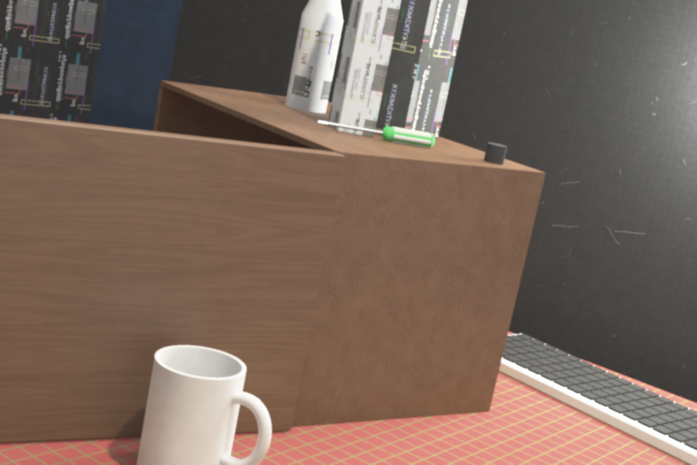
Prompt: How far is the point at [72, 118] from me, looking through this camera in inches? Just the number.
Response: 142.5

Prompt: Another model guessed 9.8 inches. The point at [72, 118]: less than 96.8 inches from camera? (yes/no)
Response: no

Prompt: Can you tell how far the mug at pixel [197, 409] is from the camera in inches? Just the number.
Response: 33

